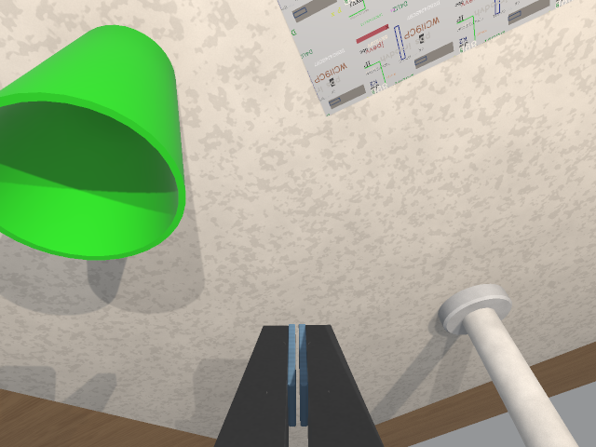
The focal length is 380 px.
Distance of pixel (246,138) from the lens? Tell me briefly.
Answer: The range from the camera to pixel (246,138) is 27.5 centimeters.
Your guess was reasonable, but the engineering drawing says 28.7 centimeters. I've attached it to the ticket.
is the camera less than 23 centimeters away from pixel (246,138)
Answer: No.
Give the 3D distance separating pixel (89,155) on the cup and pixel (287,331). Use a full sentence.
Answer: The Euclidean distance from pixel (89,155) on the cup to pixel (287,331) measures 19.2 centimeters.
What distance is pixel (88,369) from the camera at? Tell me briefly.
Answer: Pixel (88,369) is at a depth of 48.3 centimeters.
